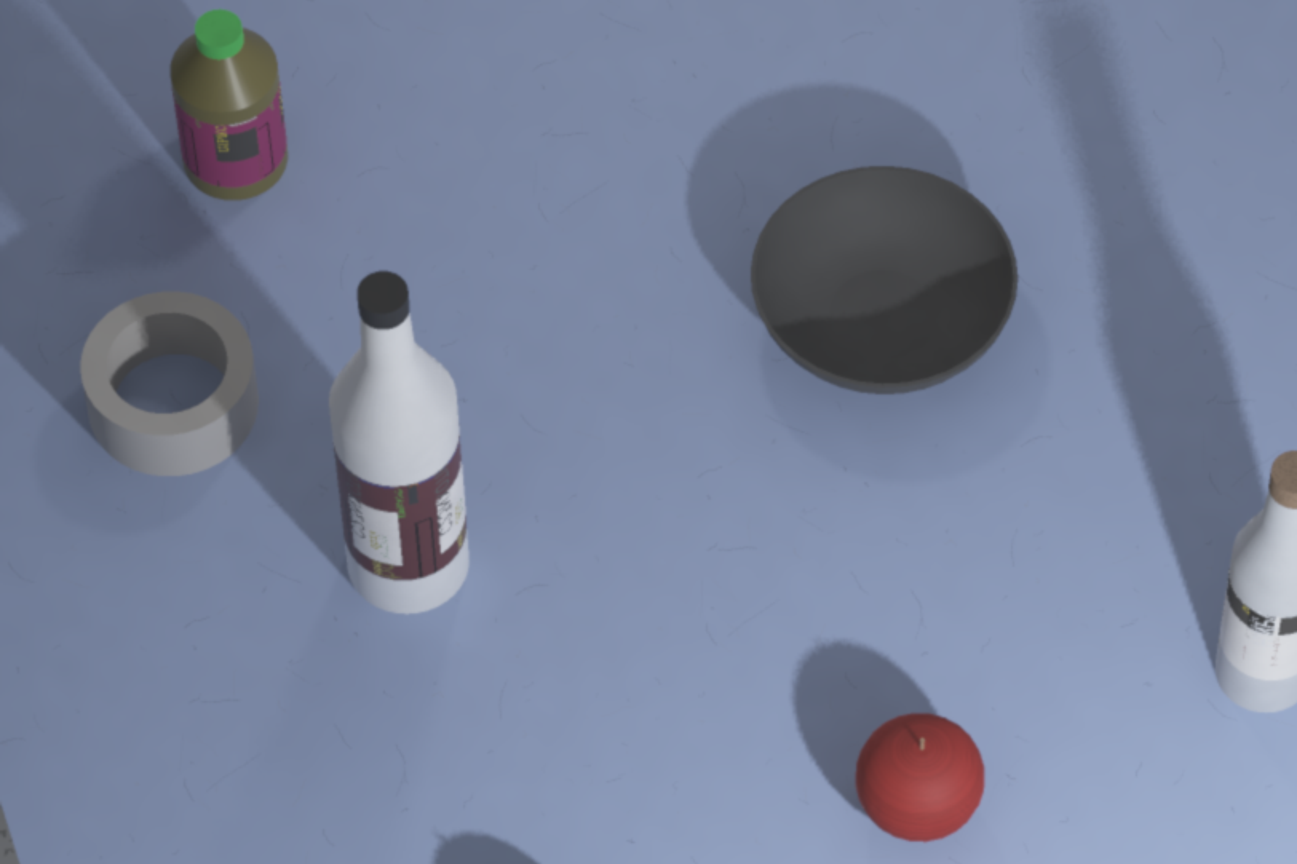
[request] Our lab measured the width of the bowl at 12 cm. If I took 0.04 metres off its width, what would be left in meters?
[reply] 0.08 metres
